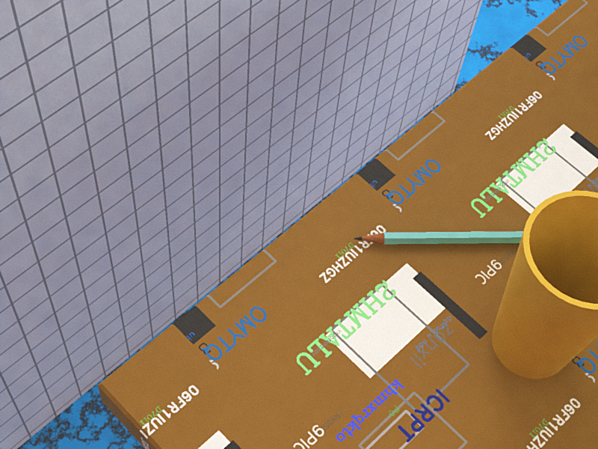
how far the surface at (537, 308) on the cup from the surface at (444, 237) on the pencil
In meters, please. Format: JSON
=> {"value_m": 0.12}
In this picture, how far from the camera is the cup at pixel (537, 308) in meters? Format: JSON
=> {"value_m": 0.53}
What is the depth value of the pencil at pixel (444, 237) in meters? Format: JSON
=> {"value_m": 0.64}
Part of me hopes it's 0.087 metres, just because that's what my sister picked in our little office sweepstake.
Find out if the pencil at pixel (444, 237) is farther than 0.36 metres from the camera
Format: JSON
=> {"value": true}
